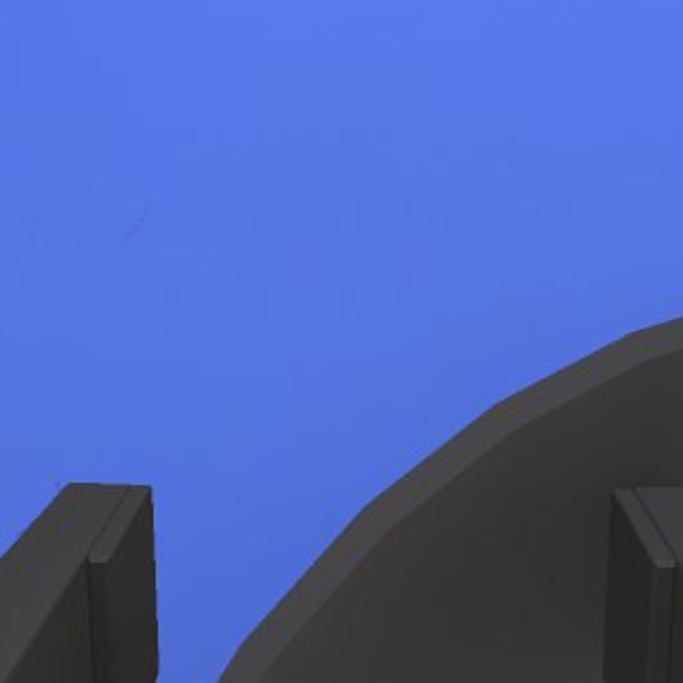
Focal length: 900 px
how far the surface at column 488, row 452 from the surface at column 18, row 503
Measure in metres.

0.076m or so.

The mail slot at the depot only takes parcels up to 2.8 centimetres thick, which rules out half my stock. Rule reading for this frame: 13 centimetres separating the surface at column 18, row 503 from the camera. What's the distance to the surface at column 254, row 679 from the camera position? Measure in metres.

It's 0.081m away.

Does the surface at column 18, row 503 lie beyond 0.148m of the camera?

no

